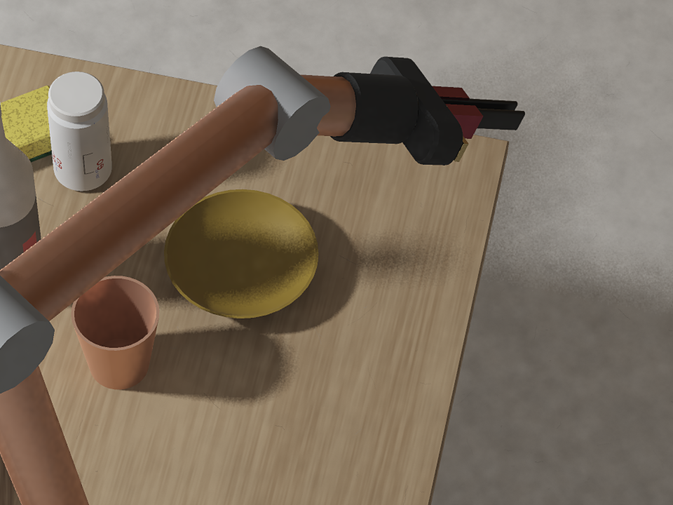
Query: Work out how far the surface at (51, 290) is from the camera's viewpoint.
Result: Roughly 1.89 m.
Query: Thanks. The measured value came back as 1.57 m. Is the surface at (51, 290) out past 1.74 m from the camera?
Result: No.
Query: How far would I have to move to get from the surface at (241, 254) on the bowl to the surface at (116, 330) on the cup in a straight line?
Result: It comes to 0.13 m.
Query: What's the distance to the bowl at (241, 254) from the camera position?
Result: 2.22 m from the camera.
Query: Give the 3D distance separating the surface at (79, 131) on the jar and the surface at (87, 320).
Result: 0.17 m
